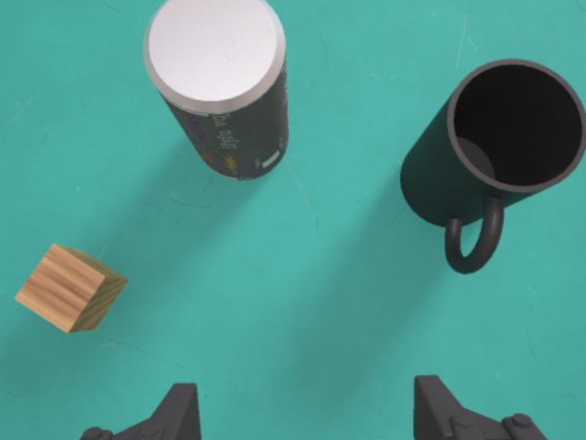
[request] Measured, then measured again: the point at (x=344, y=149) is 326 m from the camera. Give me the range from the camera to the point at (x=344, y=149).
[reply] About 326 mm, going by the photo. Is 326 m a typo?
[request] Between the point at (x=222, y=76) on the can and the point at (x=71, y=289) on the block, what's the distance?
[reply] approx. 160 mm
